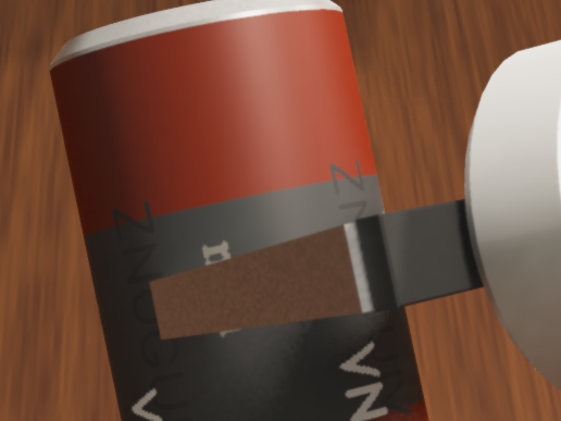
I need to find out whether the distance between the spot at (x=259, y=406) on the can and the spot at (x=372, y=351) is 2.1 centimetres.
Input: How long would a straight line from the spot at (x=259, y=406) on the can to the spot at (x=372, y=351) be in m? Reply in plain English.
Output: Approximately 0.028 metres.
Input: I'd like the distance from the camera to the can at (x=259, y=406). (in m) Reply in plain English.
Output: It's 0.453 metres away.
